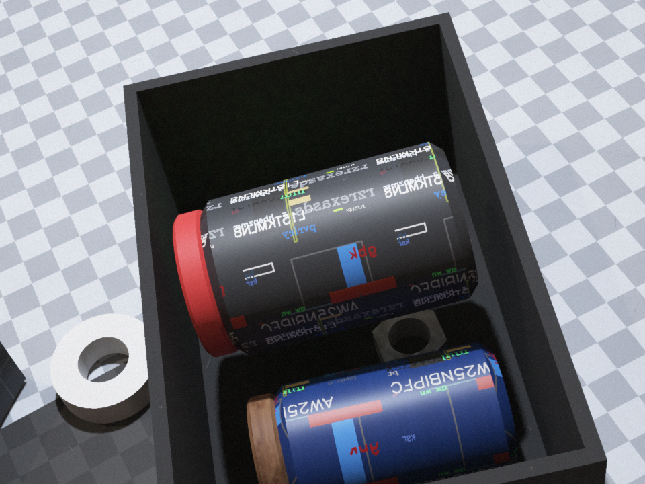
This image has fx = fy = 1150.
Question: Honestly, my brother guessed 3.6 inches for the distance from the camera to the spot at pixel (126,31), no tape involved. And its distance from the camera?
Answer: Its depth is about 35.7 inches.

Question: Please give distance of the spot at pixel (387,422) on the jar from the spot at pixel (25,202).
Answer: That's roughly 13.9 inches.

